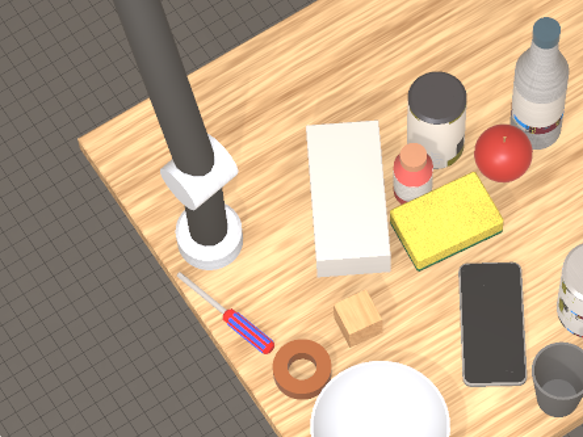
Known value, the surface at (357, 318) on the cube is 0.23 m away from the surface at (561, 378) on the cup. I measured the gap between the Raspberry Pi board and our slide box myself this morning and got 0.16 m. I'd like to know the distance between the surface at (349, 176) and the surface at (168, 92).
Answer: 0.35 m
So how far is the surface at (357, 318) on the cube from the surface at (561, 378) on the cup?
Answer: 0.23 m
